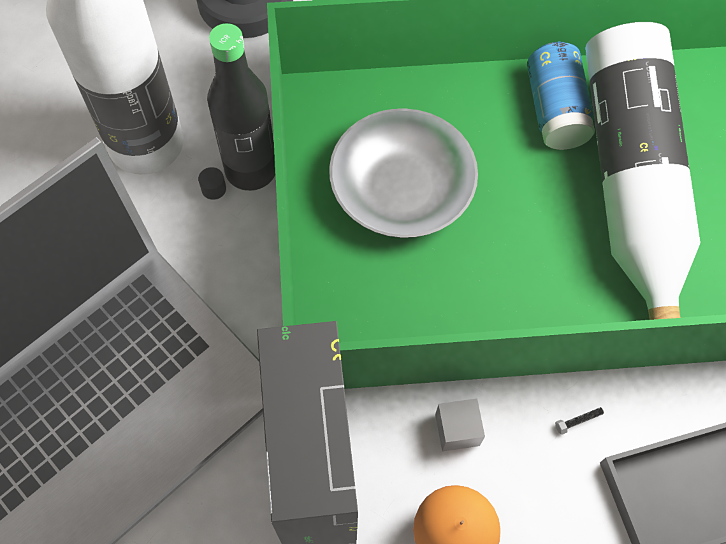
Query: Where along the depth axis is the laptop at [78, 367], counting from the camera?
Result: About 926 mm.
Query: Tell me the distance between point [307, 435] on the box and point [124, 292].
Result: About 355 mm.
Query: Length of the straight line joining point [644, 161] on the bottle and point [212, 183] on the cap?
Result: About 455 mm.
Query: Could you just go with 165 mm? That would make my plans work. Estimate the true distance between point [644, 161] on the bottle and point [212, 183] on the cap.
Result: About 455 mm.
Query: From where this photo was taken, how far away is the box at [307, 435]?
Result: About 691 mm.
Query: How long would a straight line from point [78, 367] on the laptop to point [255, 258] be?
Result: About 216 mm.
